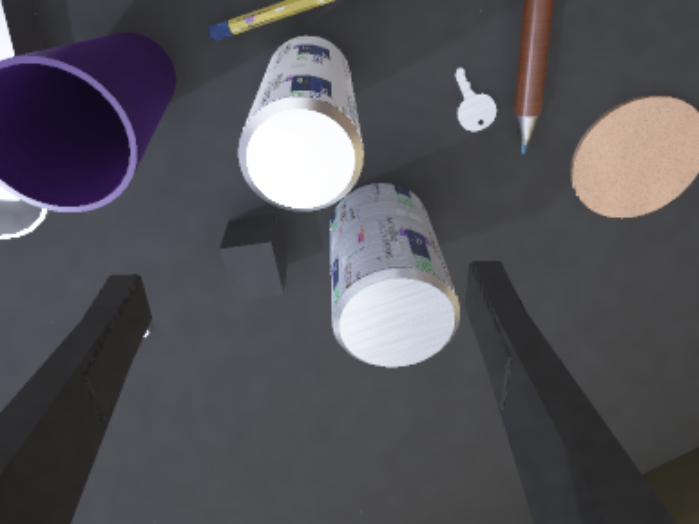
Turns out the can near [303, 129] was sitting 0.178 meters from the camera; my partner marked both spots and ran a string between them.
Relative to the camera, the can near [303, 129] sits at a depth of 0.178 meters.
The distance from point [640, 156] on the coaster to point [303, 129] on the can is 0.249 meters.
